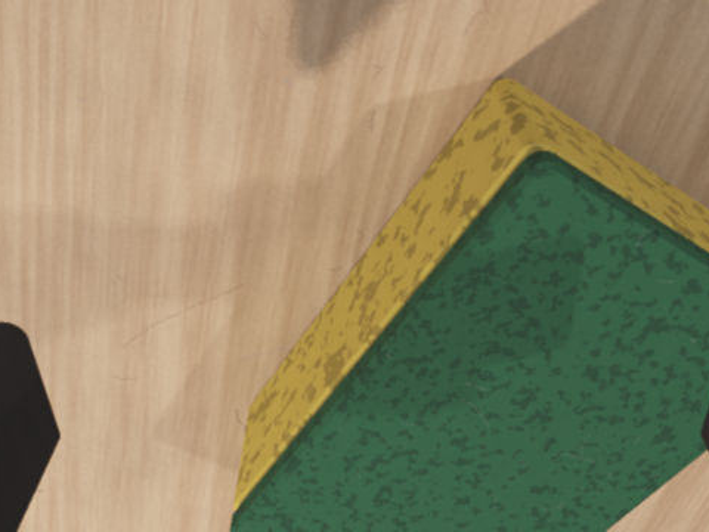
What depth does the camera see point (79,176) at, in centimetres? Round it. Close to 16 cm.
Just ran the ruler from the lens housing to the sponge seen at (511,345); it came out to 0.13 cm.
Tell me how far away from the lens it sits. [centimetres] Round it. That 0.13 cm doesn't fit this picture. I'd estimate 13 cm.
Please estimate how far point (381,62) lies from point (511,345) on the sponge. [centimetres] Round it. 6 cm or so.
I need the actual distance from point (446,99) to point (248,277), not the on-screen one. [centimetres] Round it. 6 cm or so.
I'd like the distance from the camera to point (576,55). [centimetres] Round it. The camera is 15 cm from point (576,55).
